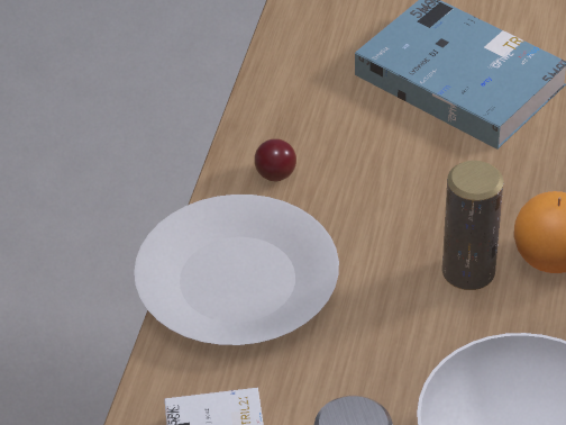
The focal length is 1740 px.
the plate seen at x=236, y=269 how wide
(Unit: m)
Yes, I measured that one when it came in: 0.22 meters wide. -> 0.22 meters
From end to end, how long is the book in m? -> 0.22 meters
